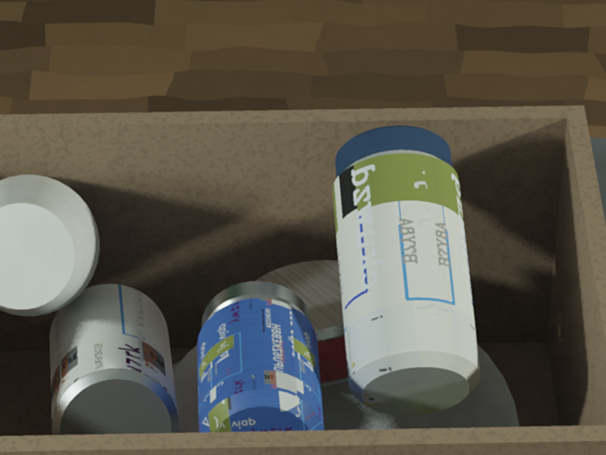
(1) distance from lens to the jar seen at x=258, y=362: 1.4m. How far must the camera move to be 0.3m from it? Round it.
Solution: 1.1m
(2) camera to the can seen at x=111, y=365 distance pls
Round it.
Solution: about 1.4m
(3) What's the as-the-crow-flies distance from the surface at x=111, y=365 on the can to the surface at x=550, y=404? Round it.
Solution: about 0.3m
